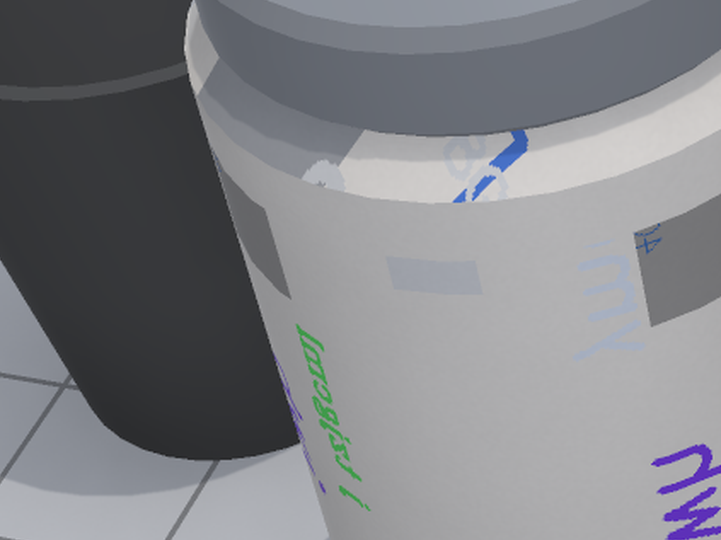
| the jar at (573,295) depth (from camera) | 33.2cm |
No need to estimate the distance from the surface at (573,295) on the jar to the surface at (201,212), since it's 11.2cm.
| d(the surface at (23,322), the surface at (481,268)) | 19.4cm |
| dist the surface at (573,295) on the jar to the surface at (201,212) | 11.2cm |
